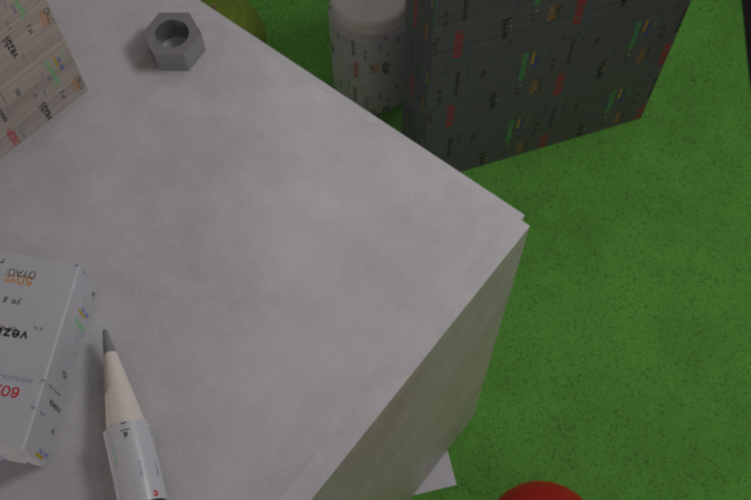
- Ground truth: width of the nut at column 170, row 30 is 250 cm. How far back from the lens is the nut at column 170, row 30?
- 51.2 cm
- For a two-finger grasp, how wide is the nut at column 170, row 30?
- Roughly 2.6 cm. The 250 cm figure must have the wrong number or unit.
